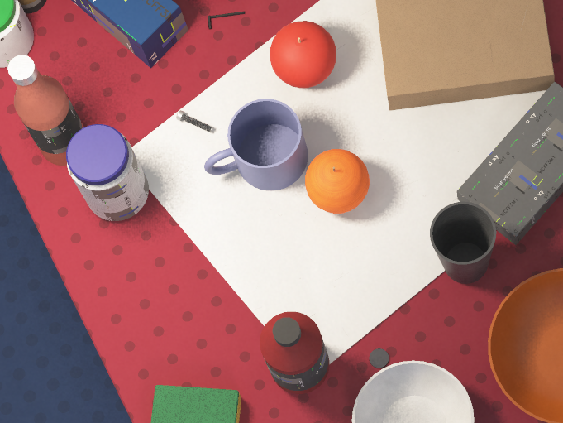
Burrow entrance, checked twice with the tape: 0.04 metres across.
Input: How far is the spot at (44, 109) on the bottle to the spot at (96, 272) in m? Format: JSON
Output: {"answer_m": 0.22}
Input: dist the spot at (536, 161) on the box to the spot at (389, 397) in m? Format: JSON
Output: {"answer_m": 0.32}
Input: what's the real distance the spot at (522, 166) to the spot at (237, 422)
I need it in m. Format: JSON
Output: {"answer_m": 0.44}
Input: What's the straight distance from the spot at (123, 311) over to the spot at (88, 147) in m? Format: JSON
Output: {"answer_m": 0.21}
